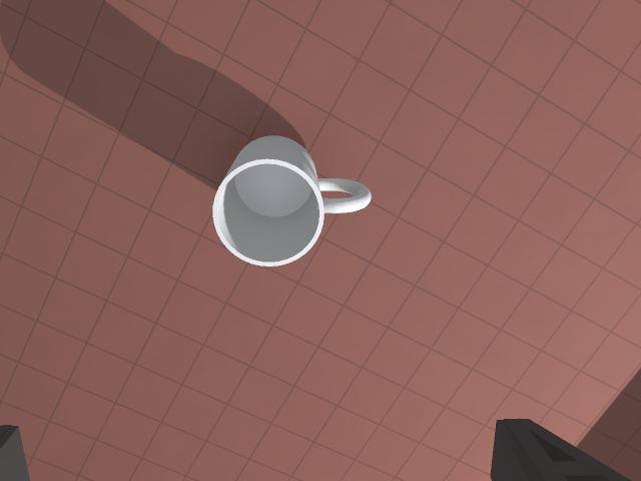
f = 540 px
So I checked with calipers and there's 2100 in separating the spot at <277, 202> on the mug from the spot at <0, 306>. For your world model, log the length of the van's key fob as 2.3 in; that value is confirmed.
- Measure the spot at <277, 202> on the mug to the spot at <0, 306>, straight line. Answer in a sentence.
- I think there's been a mix-up: it looks like 10.4 in, not 2100 in.
